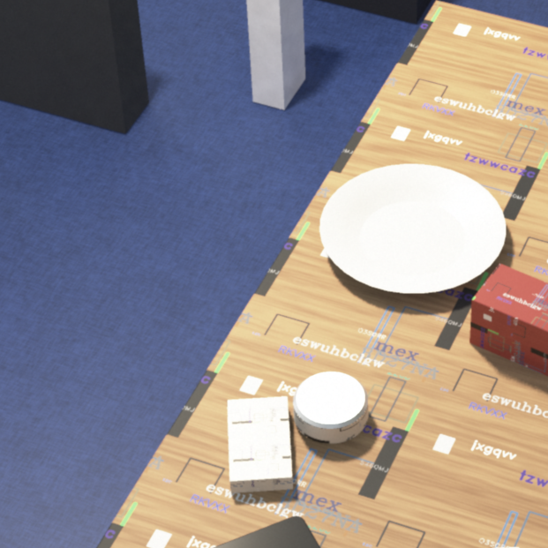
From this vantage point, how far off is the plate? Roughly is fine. 234cm
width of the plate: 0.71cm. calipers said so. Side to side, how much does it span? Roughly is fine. Roughly 23cm. The 0.71cm figure must have the wrong number or unit.
